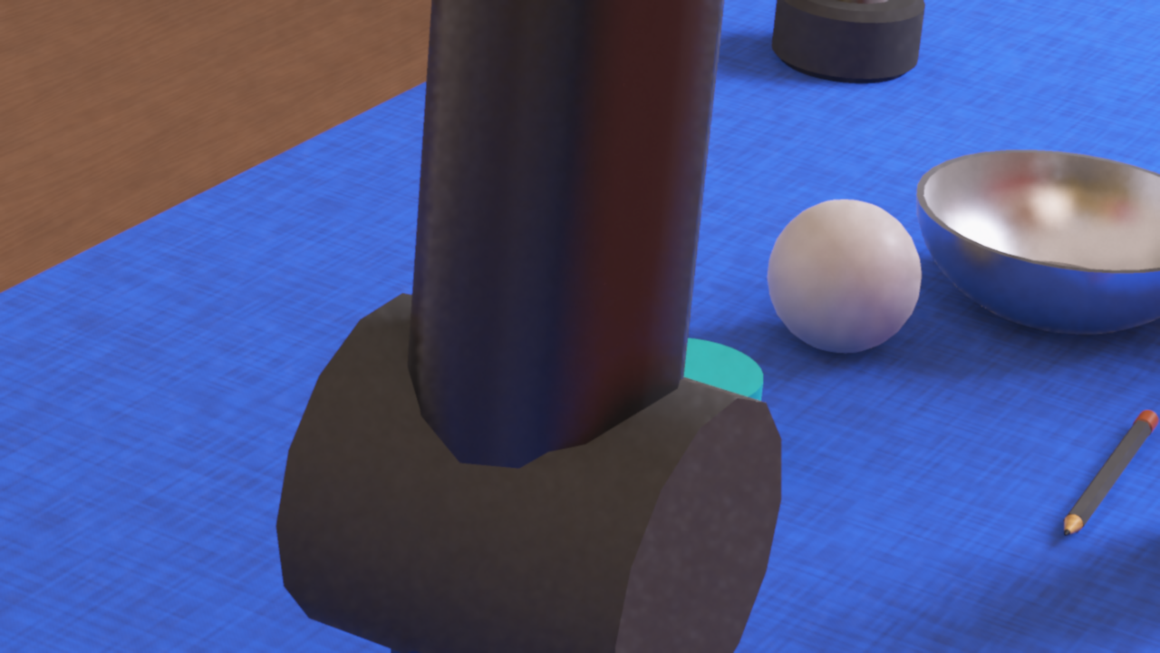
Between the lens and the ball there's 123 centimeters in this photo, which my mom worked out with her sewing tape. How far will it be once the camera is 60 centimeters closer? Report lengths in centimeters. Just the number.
63
